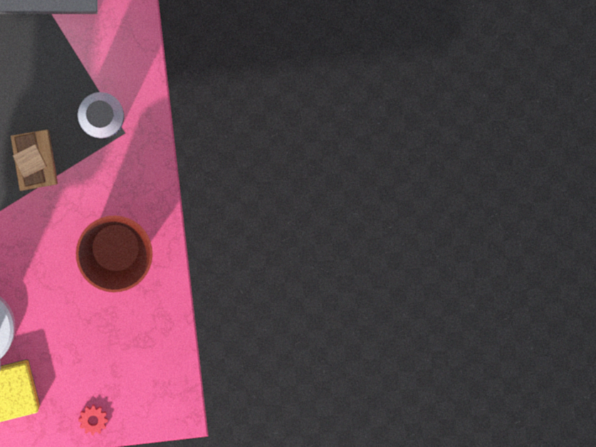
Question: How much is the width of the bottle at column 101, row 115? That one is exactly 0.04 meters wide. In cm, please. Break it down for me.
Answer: True span ≈ 4.0 cm (given)
There's nothing to calculate: the width is 4.0 cm.
